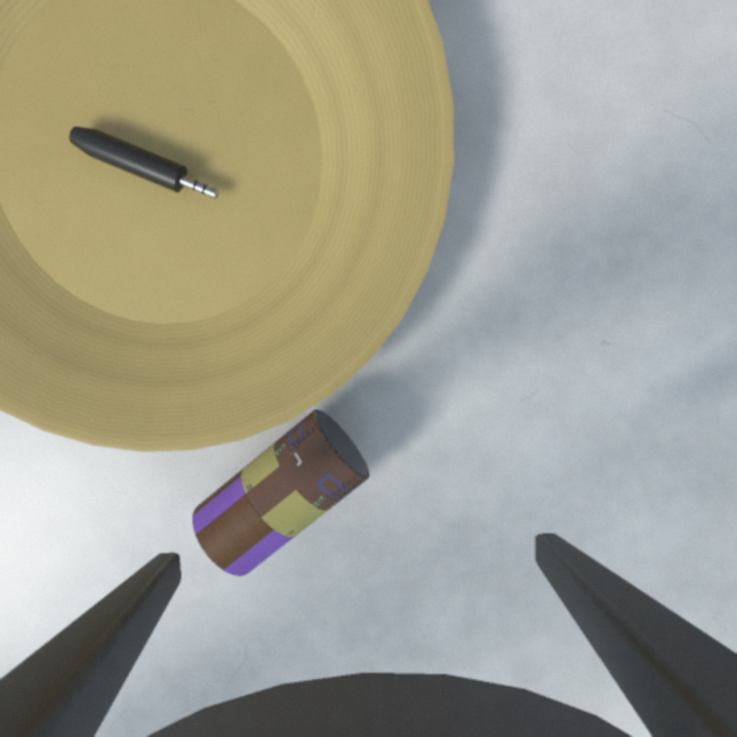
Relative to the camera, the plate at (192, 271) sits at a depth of 7.8 inches.
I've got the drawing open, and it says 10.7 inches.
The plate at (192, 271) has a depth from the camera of 10.7 inches.
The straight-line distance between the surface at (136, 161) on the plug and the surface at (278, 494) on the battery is 6.8 inches.
